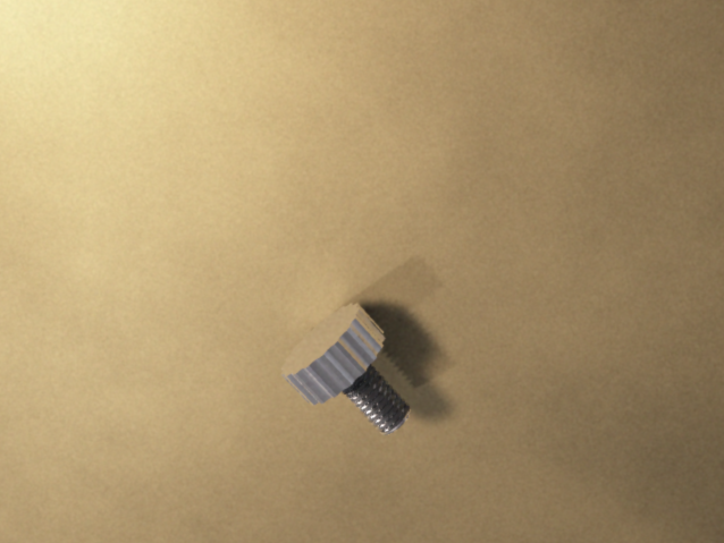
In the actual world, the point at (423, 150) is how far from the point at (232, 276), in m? ~0.09 metres.
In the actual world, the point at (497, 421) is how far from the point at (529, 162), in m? ~0.11 metres.
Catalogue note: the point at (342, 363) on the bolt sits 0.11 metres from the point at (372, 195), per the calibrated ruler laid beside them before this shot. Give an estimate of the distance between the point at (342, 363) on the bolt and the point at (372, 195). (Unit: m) 0.11 metres.
